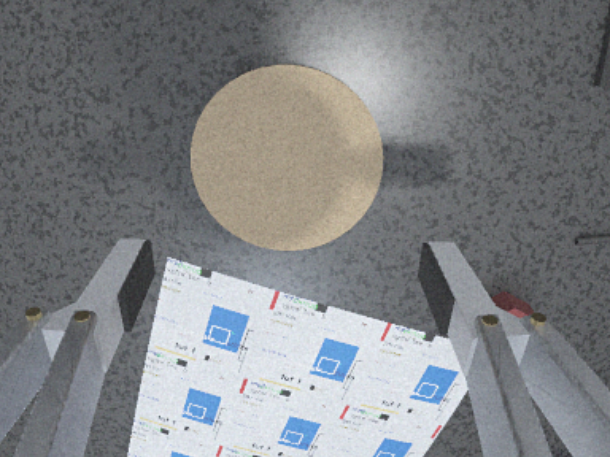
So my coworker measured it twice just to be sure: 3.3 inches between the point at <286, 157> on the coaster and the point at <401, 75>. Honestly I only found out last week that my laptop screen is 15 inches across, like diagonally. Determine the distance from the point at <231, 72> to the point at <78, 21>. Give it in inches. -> 4 inches.
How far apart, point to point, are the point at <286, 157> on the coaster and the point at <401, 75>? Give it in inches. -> 3.3 inches.
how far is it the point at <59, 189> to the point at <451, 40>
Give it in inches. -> 10.6 inches.
